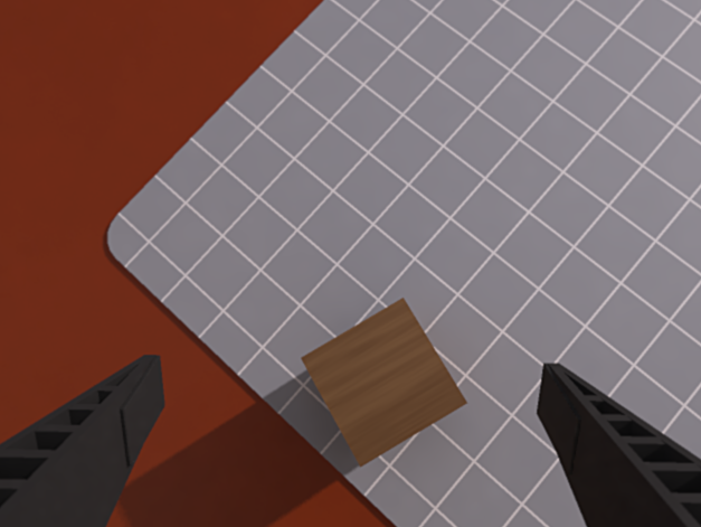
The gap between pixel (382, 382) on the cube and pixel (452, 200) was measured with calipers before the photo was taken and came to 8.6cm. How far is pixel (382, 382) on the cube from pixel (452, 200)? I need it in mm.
86
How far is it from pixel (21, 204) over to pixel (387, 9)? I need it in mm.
179
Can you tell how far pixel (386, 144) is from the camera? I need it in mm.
243
